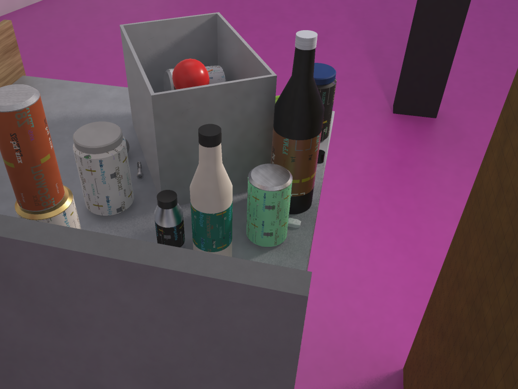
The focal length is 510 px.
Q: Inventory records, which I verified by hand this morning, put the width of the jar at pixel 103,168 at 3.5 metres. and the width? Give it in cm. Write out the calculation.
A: 3.5 metres can't be right, so I'll go by the picture.
Depth ≈ 83.5 cm
Edge pixels: (79, 173), (129, 163)
Size in the image = √((129 - 79)² + (173 - 163)²) = 51 px
True size = depth · size in the image / focal length = 83.5 · 51 / 510 = 8.3 cm
